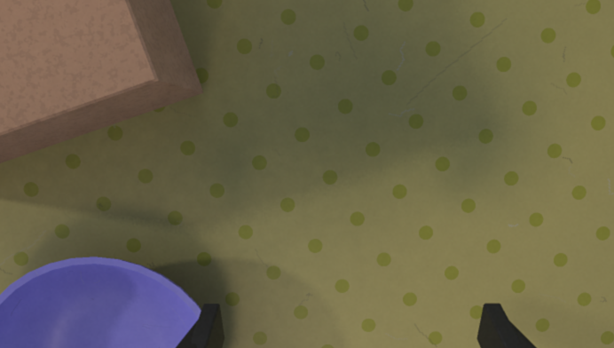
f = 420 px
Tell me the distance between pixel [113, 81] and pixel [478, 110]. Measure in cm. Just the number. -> 16.1
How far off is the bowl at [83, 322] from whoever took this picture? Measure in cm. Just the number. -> 21
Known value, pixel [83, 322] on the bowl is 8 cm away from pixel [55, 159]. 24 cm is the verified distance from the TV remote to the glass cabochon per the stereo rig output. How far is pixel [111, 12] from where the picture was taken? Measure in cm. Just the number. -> 13.1
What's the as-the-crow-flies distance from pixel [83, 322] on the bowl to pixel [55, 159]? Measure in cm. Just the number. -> 8
